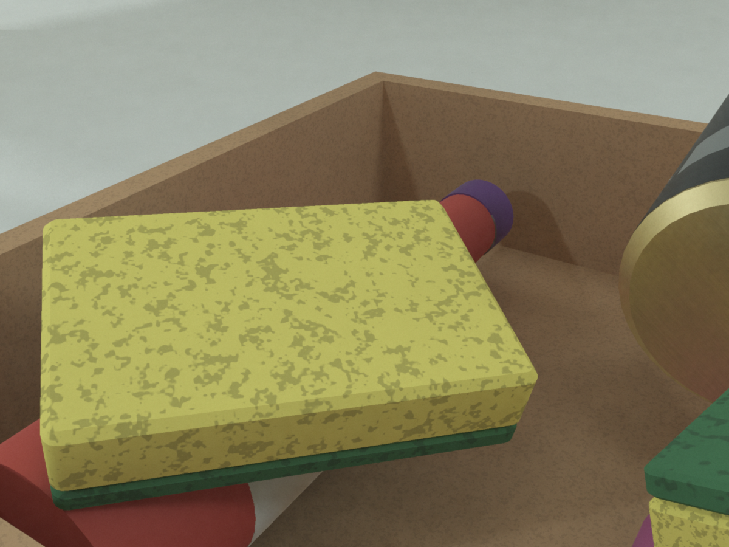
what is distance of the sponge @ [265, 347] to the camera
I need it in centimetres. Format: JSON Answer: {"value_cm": 17.6}
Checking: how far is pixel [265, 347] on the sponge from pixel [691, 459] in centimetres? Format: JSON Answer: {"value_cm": 8.8}
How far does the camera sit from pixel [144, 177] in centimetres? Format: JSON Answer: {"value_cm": 28.6}
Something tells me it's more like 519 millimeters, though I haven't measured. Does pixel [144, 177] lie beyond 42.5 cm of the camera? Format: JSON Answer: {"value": false}
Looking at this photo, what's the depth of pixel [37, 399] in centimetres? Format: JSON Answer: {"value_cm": 26.1}
